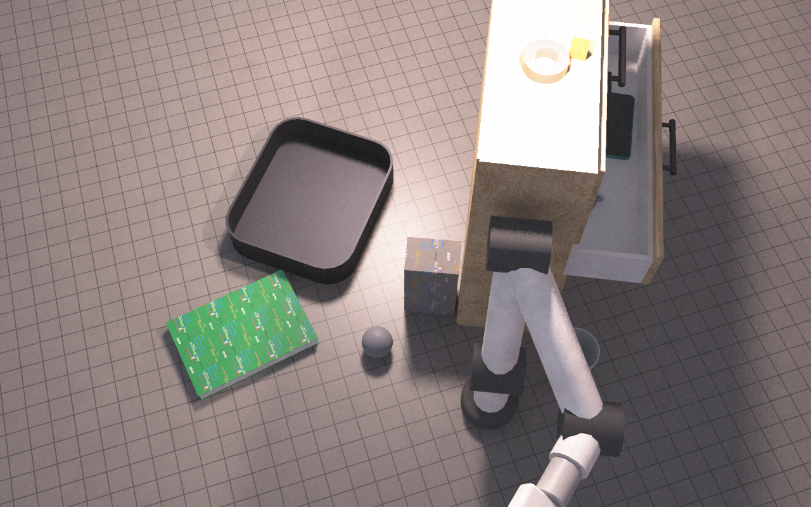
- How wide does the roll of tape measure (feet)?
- That'd be about 0.2ft.
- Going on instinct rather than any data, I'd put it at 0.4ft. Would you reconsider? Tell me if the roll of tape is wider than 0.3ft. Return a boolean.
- false
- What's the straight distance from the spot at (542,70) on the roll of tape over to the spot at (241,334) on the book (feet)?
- I get 2.4ft.
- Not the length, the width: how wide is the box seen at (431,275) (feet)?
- Around 0.3ft, I'd say.
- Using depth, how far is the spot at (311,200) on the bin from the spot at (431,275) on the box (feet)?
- Straight line: 1.2ft.
